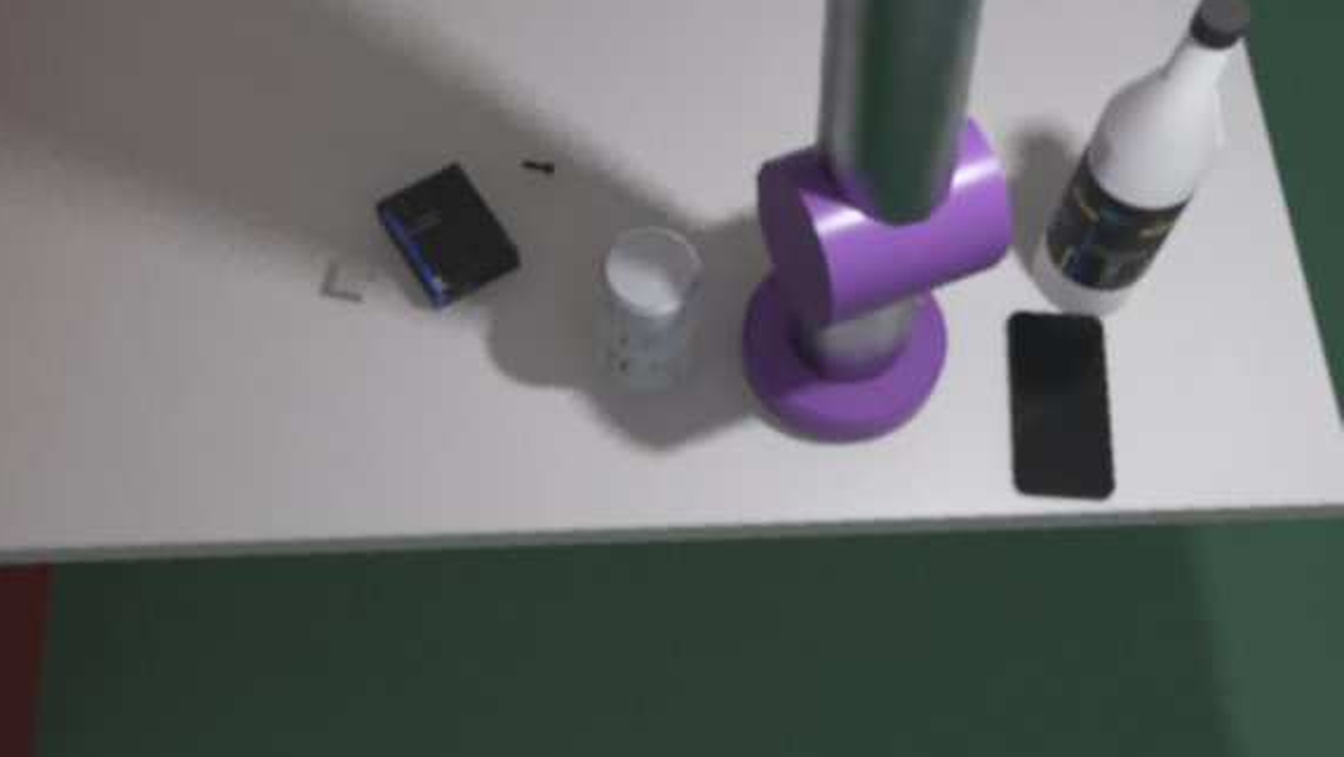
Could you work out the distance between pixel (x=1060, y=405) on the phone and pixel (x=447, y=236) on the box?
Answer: 45.4 cm.
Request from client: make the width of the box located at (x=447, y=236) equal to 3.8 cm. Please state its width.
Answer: 7.2 cm.
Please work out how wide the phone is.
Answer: 6.8 cm.
